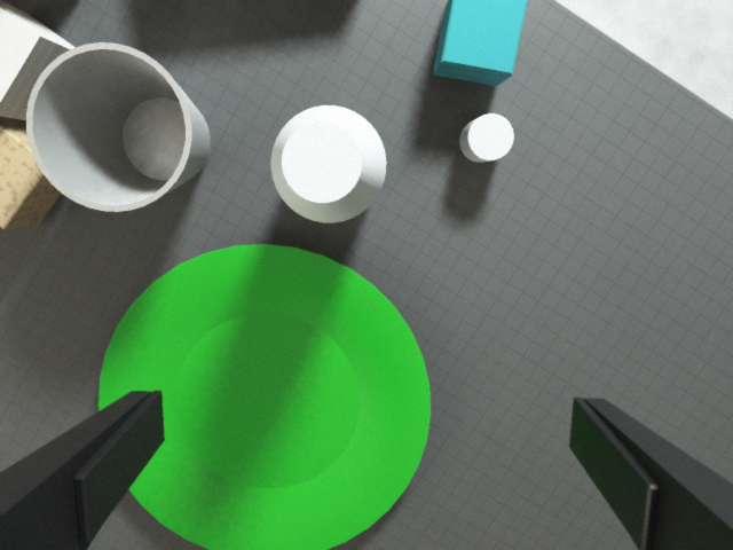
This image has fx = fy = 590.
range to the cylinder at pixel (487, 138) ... 34 centimetres
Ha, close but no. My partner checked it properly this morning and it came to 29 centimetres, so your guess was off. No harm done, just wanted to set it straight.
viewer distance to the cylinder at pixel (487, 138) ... 29 centimetres
